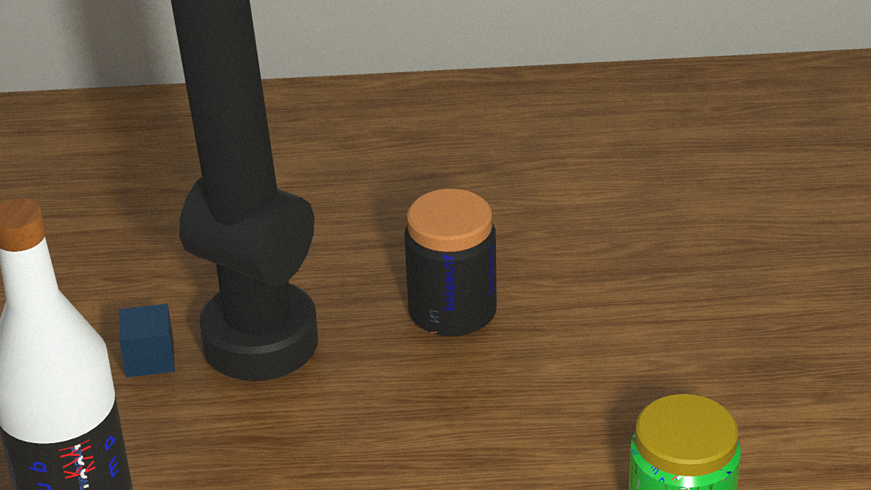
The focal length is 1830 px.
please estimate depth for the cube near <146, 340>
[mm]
1398 mm
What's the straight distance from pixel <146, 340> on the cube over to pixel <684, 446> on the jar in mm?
436 mm
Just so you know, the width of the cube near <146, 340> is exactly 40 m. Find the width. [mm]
I think there's been a mix-up: it looks like 40 mm, not 40 m.
